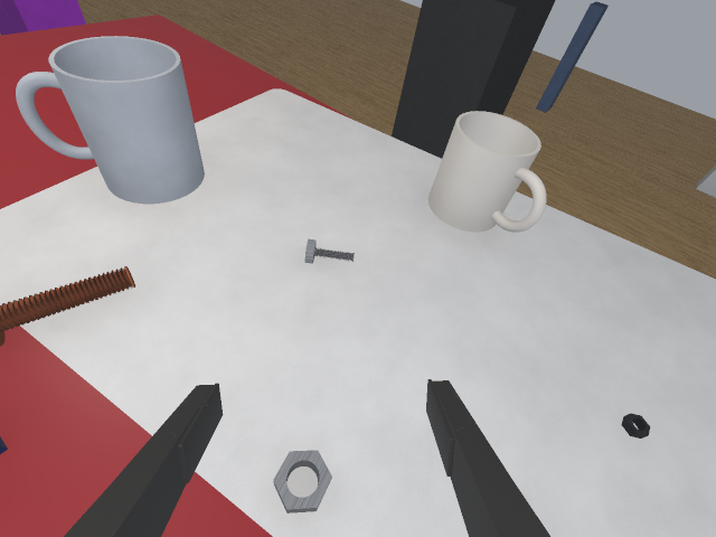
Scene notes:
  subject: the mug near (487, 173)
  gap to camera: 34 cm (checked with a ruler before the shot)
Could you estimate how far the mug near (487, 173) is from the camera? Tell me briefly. Based on your figure, 34 cm.
